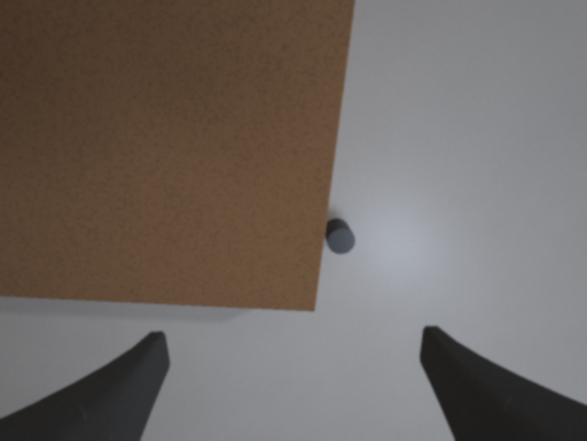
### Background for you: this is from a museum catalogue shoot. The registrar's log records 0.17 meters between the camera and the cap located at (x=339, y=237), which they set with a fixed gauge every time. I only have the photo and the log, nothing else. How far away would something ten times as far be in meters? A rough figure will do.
1.7 meters.

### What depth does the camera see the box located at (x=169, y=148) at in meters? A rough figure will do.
0.14 meters.

